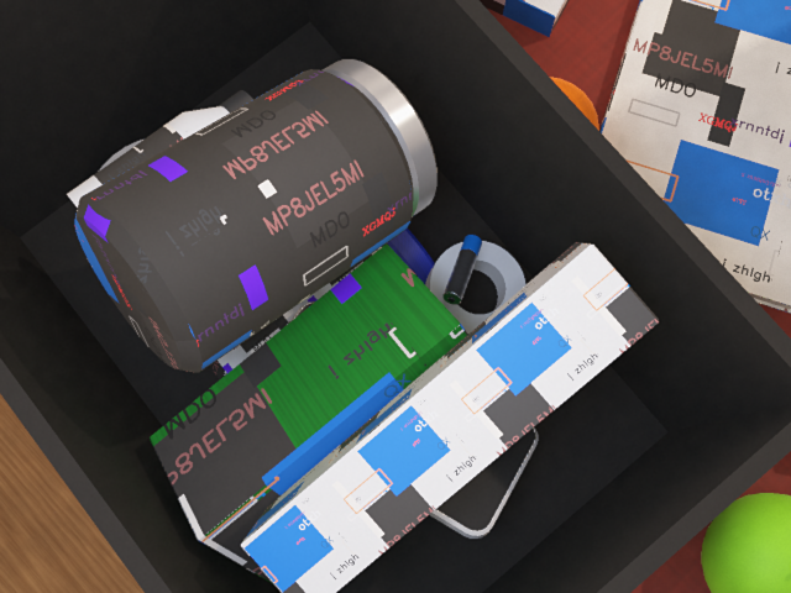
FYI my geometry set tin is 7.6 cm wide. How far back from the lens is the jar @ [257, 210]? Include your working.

True size ≈ 8.1 cm
Edges: (210, 125), (319, 288)
Size in the image = sqrt((319 - 210)^2 + (288 - 125)^2) = 196 px
Focal length ≈ 930 px
Distance = focal length * true size / size in the image = 930 * 8.1 / 196 = 38.4 cm
